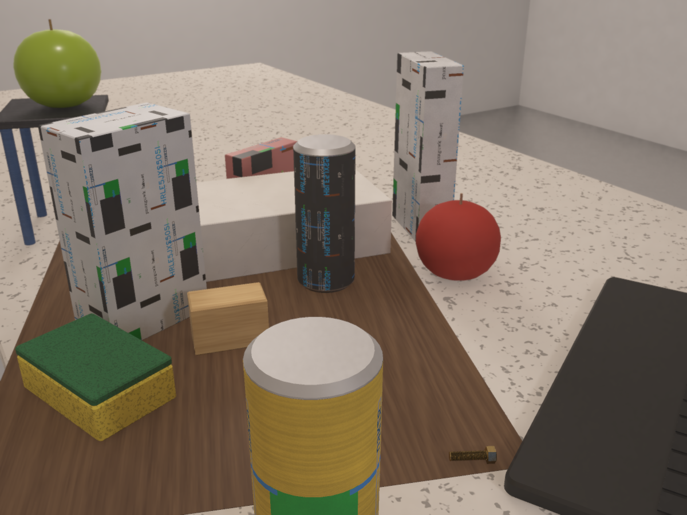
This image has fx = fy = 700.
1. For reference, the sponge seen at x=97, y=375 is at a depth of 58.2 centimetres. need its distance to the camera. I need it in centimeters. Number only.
58.2
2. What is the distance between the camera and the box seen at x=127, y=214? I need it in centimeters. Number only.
65.4
